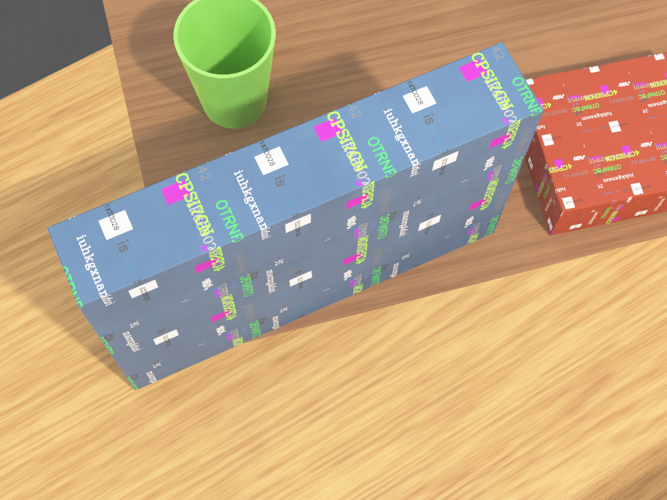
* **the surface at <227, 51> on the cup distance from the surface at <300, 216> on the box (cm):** 28
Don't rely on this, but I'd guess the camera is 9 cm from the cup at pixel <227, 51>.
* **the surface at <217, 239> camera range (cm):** 63
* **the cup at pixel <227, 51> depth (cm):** 88
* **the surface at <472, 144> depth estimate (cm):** 66
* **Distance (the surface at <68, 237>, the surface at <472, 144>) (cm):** 25
